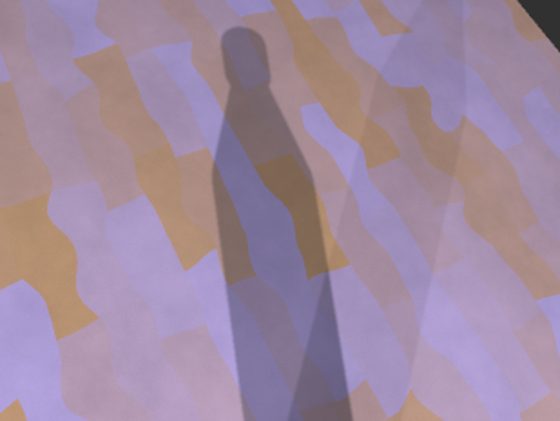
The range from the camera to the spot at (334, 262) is 42.8 centimetres.
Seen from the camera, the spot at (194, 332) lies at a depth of 38 centimetres.
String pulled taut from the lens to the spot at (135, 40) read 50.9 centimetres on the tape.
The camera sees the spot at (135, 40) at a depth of 50.9 centimetres.
